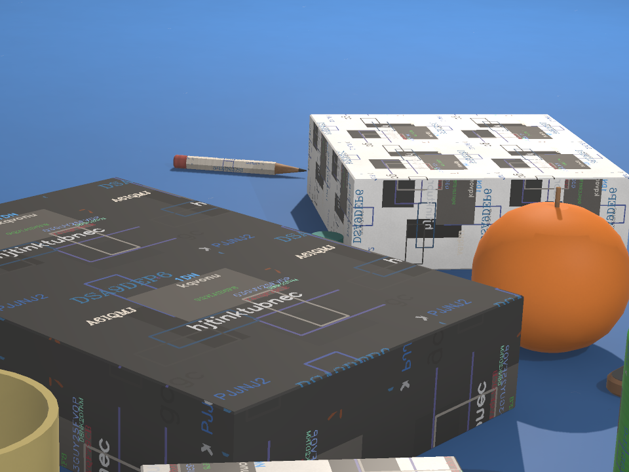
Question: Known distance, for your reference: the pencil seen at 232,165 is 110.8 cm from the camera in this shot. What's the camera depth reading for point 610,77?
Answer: 151.3 cm

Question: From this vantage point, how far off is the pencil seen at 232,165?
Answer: 110.8 cm

